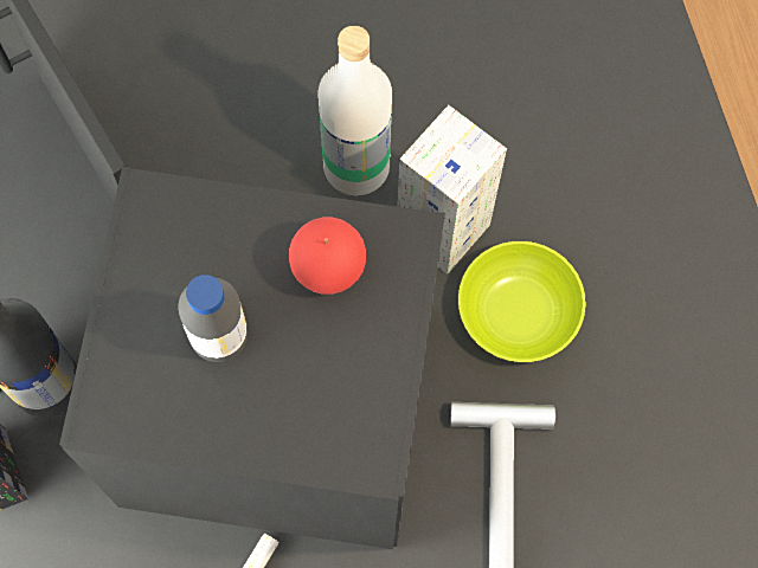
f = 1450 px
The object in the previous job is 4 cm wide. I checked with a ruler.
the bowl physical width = 14 cm
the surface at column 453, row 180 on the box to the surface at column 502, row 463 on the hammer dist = 31 cm
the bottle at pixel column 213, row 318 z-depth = 119 cm
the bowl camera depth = 161 cm
